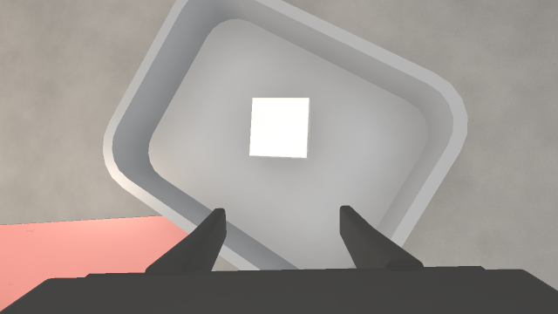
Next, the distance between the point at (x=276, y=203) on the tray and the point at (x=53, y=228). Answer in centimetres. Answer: 20.7 centimeters
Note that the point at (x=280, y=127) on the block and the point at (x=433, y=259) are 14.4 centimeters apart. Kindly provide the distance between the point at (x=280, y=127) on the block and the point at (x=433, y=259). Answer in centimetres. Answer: 14.4 centimeters
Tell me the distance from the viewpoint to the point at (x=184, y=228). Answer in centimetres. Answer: 18.2 centimeters
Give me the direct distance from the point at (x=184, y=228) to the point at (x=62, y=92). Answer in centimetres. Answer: 19.2 centimeters
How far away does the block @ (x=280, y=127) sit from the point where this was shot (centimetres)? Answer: 19.3 centimeters
